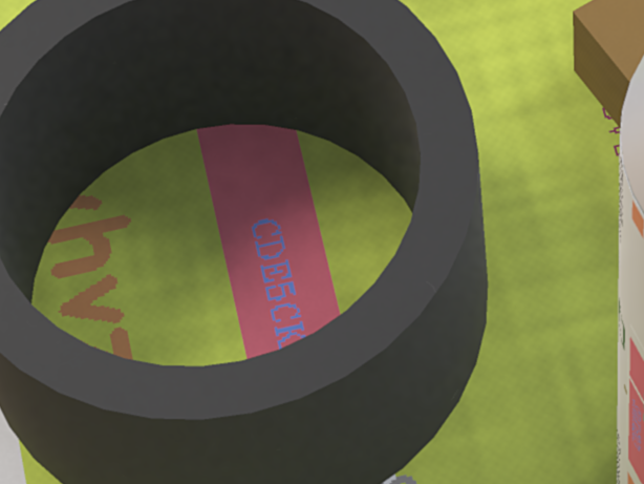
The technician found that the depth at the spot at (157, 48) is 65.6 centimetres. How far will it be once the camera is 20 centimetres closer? 45.6 centimetres.
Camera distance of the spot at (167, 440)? 59.8 centimetres.
